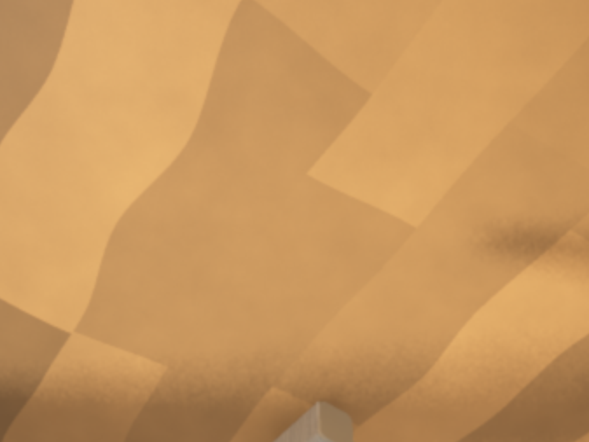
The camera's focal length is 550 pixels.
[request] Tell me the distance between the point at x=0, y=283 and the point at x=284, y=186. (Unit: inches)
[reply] 5.7in
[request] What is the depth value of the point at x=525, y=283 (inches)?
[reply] 10.1in
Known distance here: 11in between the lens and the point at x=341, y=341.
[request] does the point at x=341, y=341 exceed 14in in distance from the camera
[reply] no
